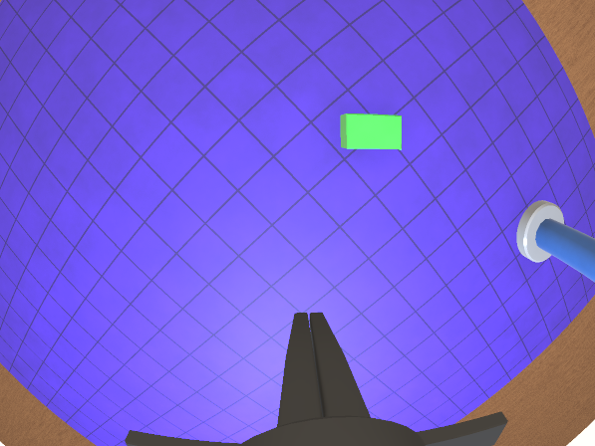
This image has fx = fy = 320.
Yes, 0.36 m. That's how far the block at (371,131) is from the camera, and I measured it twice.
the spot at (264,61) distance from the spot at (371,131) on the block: 0.164 m
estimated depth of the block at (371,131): 0.36 m
